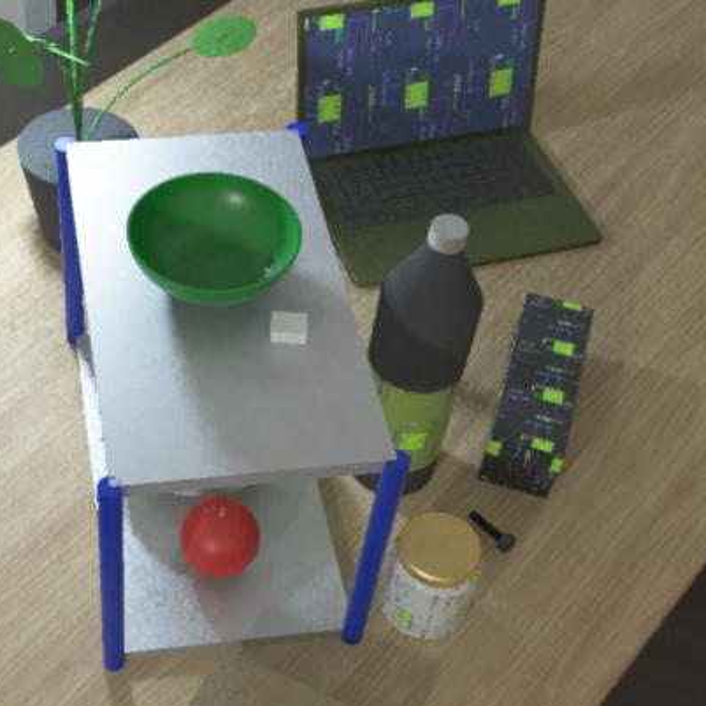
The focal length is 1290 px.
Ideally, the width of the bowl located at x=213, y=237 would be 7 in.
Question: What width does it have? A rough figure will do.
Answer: roughly 6 in

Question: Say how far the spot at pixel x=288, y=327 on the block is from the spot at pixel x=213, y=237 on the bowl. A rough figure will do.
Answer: roughly 5 in

